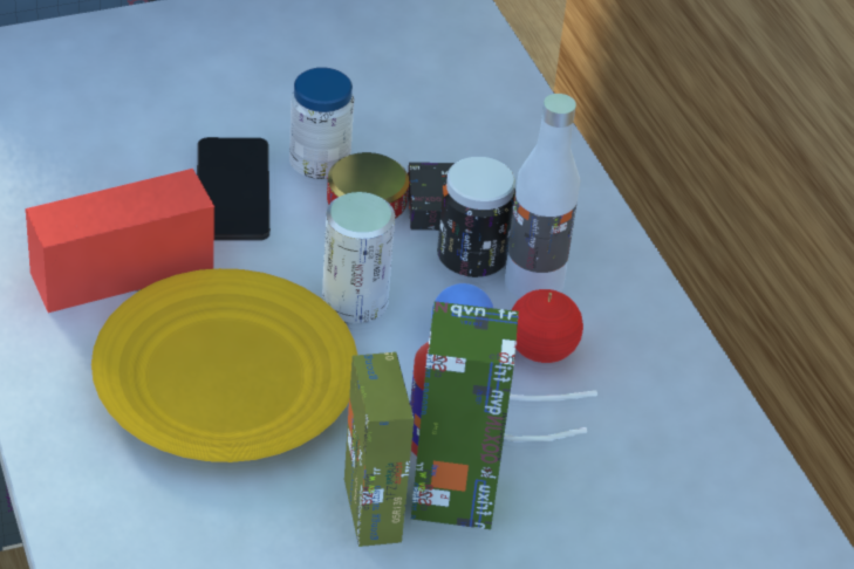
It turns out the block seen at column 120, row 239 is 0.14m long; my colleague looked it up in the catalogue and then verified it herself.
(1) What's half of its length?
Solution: 0.07m
